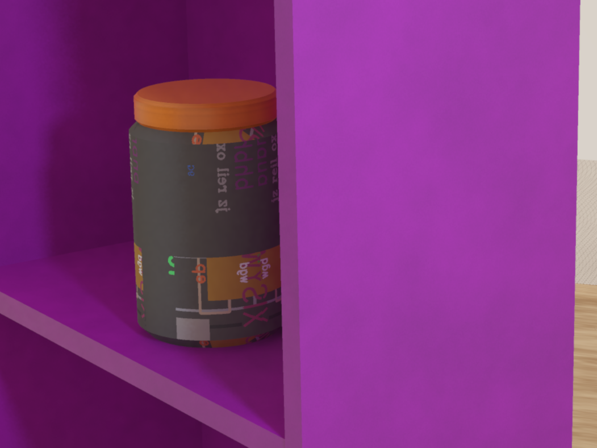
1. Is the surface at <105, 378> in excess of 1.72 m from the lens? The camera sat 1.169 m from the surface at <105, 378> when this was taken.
No.
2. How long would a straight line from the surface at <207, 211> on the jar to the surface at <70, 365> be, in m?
0.269
